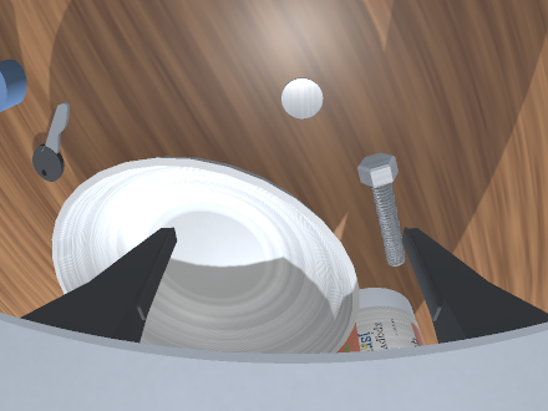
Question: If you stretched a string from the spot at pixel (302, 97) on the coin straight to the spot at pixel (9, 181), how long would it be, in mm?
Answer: about 184 millimetres

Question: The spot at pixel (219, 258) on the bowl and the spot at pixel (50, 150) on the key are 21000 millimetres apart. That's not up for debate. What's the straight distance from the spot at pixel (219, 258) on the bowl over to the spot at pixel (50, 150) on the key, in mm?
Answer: That 21000 millimetres doesn't fit this picture. I'd estimate 110 millimetres.

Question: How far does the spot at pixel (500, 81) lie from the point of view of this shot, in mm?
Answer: about 132 millimetres

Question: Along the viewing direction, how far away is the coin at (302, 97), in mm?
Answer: about 142 millimetres

